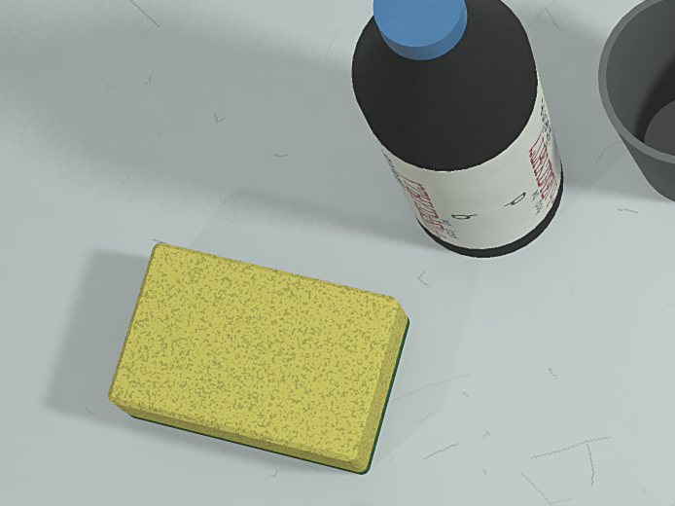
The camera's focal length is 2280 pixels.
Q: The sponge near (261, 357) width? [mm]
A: 70 mm
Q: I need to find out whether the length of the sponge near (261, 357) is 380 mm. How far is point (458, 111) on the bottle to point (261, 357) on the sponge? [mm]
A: 168 mm
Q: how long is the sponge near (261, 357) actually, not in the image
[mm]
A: 108 mm
